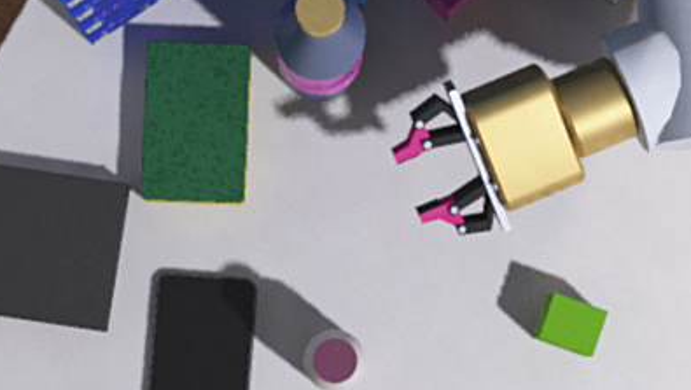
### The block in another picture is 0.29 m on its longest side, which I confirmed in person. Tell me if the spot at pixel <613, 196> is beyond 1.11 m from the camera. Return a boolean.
true

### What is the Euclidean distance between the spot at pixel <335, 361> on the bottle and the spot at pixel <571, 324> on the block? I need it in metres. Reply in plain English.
Just about 0.18 m.

